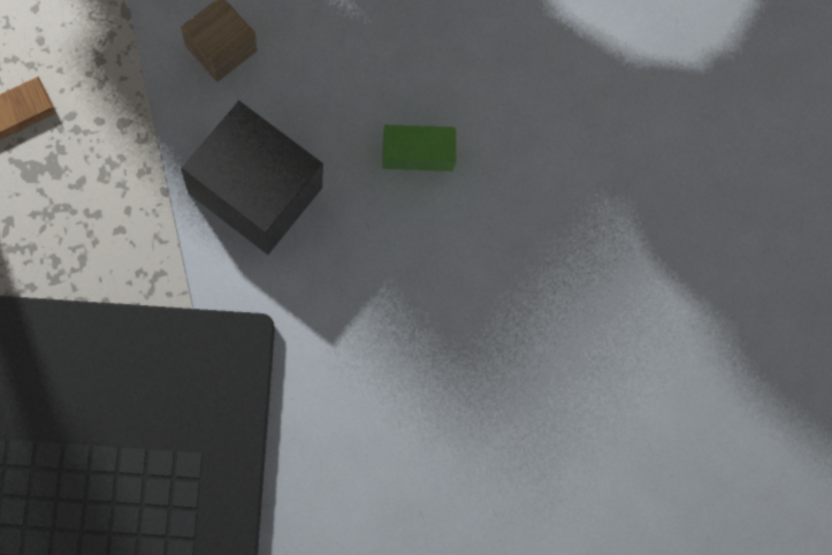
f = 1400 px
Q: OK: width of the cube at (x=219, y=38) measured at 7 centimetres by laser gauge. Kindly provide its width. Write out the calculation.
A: Actual span ≈ 7.0 cm (given)
Answer: 7.0 cm
